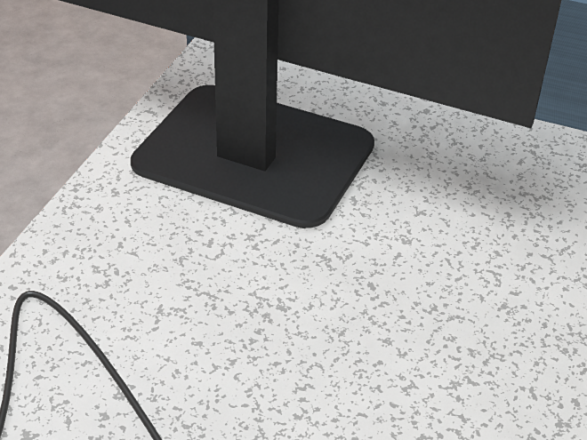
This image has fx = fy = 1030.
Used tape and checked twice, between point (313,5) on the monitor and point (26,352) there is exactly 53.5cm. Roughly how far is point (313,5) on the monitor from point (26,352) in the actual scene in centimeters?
53.5 centimeters
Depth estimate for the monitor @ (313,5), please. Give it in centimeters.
approx. 124.8 centimeters
